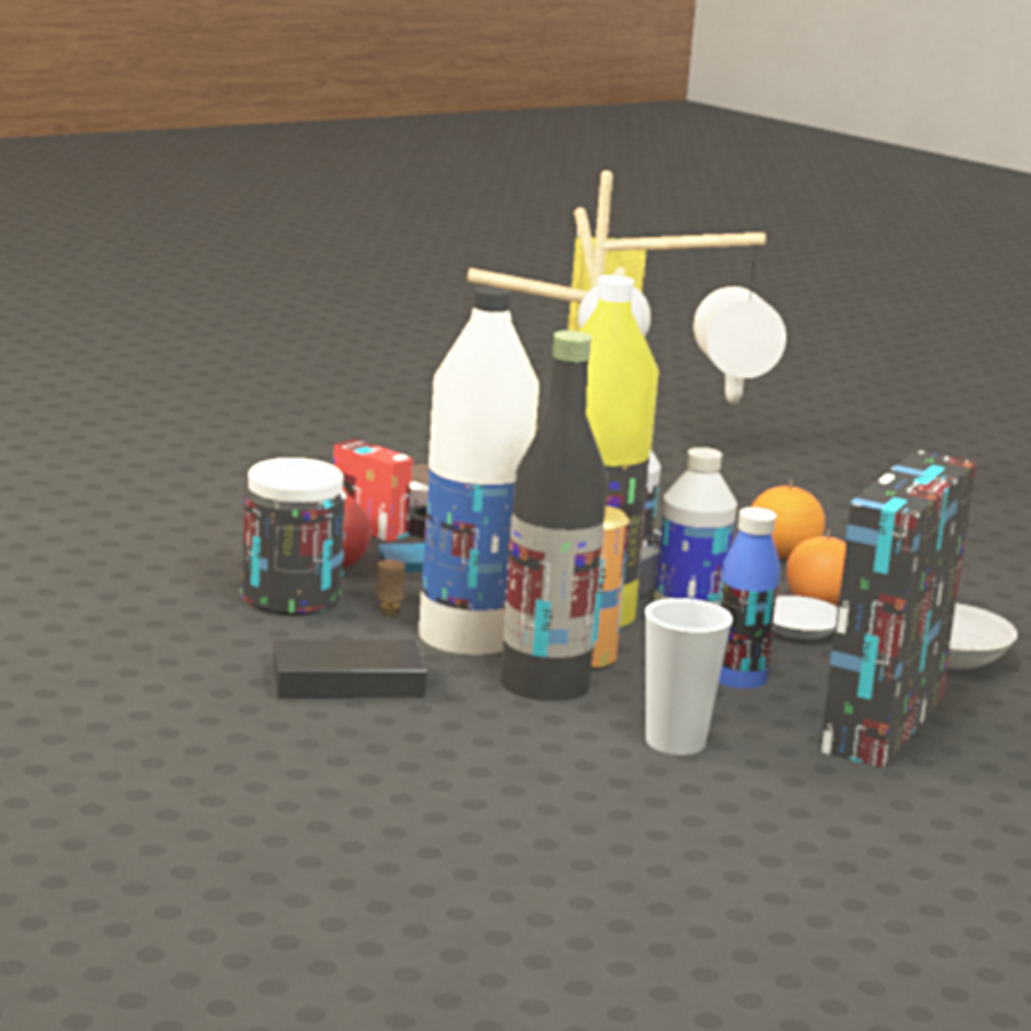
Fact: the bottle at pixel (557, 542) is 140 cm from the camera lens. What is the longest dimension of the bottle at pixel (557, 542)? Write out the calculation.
Distance = 140.0 cm (your figure)
Endpoints: (544, 701), (573, 332)
Span in the image = sqrt((573 - 544)**2 + (701 - 332)**2) = 370 px
Focal length ~ 2140 px
Physical span = distance * span in the image / focal length = 140.0 * 370 / 2140 = 24.2 cm
